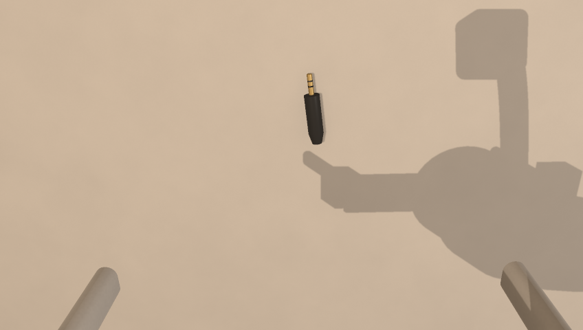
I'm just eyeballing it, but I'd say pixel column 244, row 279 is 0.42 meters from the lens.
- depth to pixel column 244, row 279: 0.36 meters.
